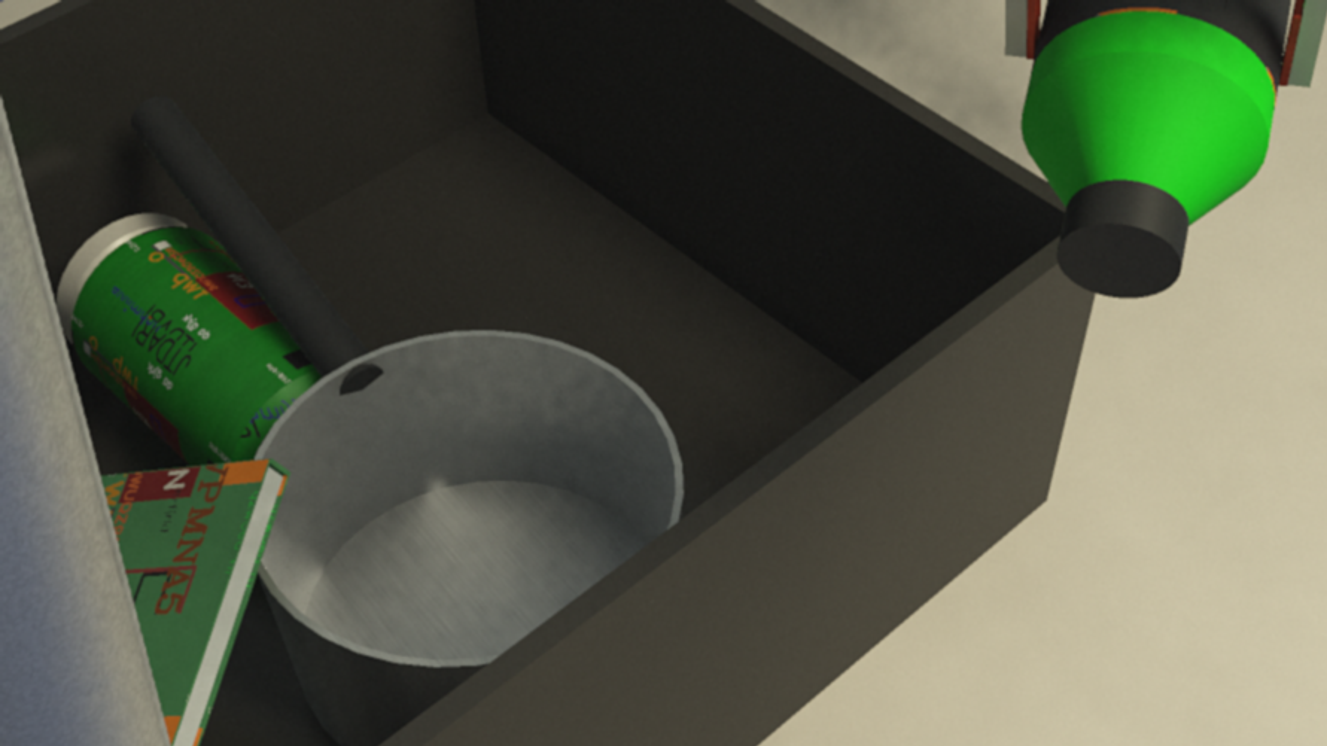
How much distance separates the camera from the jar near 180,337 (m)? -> 0.761 m
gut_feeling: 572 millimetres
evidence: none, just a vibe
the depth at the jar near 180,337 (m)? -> 0.761 m
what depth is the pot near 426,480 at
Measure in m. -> 0.8 m
